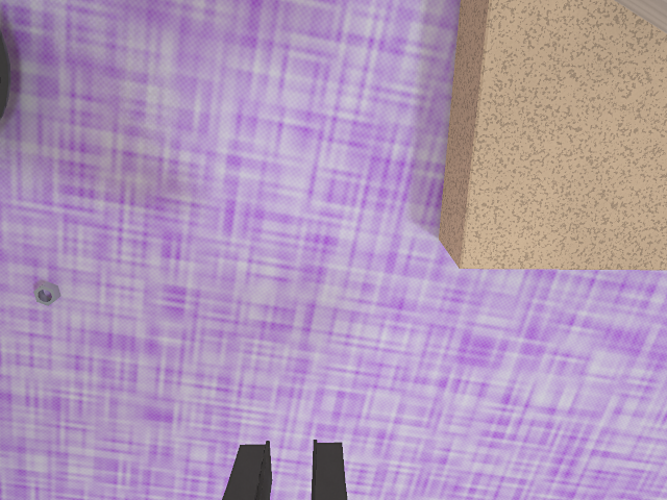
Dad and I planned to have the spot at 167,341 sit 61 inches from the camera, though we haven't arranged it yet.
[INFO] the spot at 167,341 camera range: 10 inches
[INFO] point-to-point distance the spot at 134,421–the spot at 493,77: 10 inches
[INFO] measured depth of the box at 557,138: 7 inches
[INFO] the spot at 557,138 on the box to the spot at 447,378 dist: 6 inches
